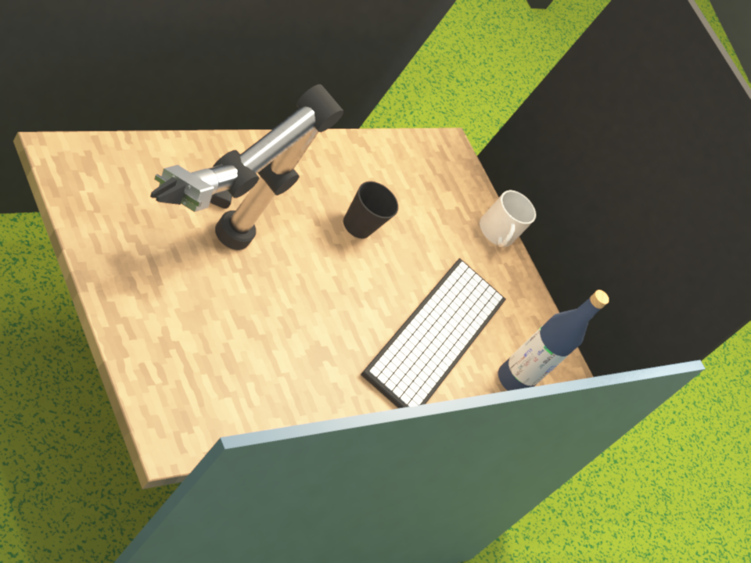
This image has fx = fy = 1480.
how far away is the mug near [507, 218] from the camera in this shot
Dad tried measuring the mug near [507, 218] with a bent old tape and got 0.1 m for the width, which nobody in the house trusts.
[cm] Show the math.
True span ≈ 8.5 cm
Opposite edges: (493, 205), (522, 232)
Apparent span = √((522 - 493)² + (232 - 205)²) = 40 px
Depth = focal length · true span / apparent span = 1480 · 8.5 / 40 = 314.5 cm
